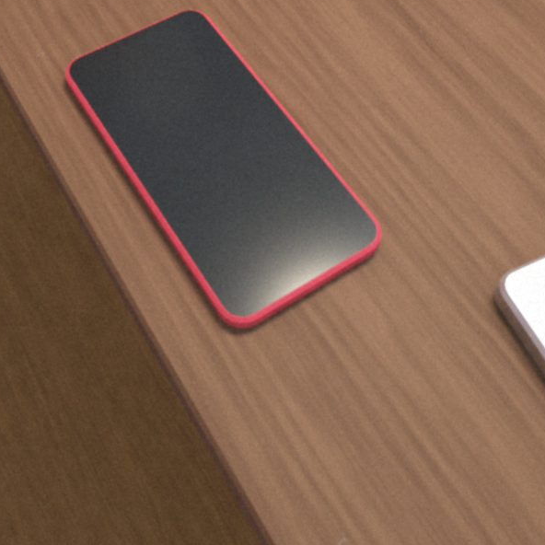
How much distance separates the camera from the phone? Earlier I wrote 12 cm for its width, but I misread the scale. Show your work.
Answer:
Physical span ≈ 7.8 cm
Edge pixels: (147, 206), (288, 114)
Span in pixels = sqrt((288 - 147)^2 + (206 - 114)^2) = 168 px
Focal length ≈ 770 px
Distance = focal length * physical span / span in pixels = 770 * 7.8 / 168 = 35.8 cm
